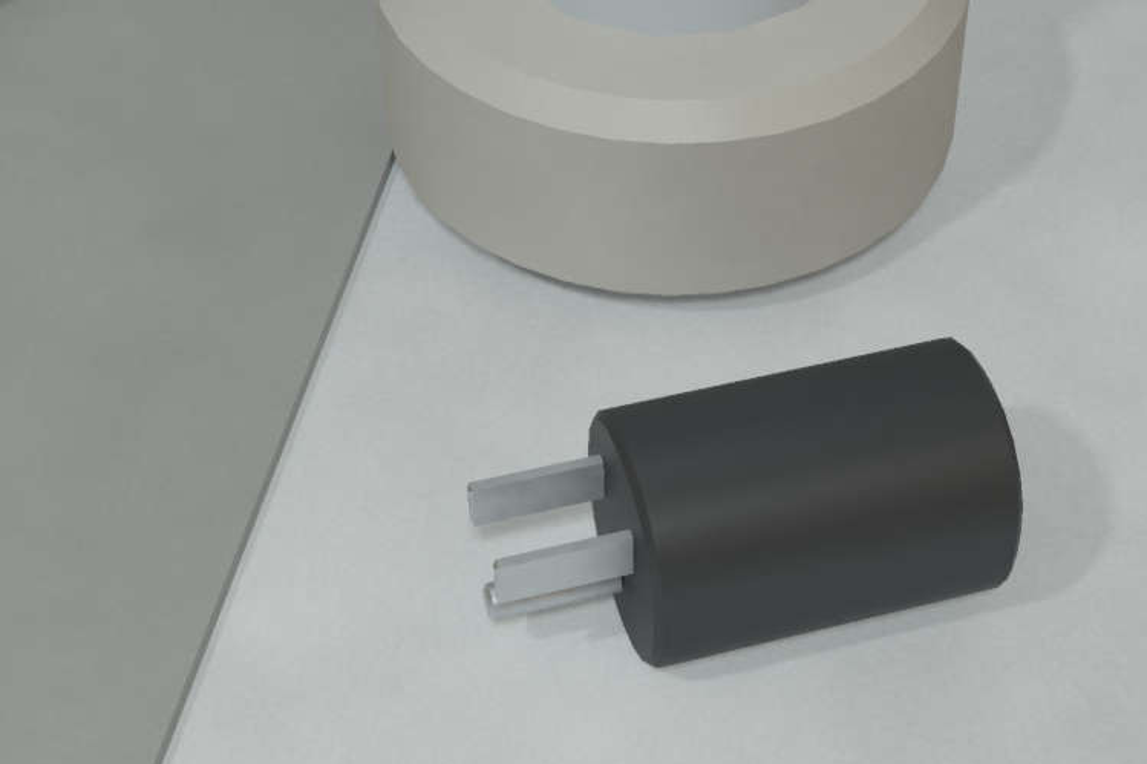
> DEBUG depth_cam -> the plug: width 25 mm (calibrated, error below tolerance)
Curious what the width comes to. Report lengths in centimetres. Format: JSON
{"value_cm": 2.5}
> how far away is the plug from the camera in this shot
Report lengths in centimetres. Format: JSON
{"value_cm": 22.1}
